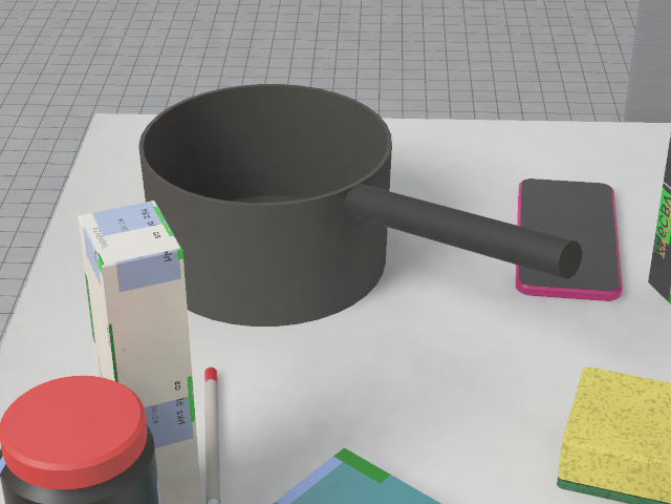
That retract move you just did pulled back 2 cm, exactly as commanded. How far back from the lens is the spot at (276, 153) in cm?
100.4
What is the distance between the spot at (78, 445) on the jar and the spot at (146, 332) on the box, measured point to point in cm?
7.4
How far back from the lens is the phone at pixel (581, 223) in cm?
98.1
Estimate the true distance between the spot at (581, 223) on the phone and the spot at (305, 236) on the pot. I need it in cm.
23.5
